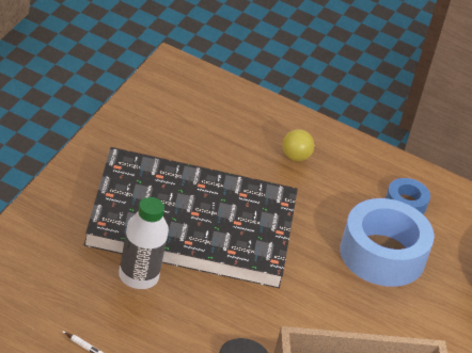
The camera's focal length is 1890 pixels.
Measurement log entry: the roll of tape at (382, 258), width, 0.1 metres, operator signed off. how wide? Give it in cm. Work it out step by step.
Actual size = 10.0 cm (given)
So the width is 10.0 cm.
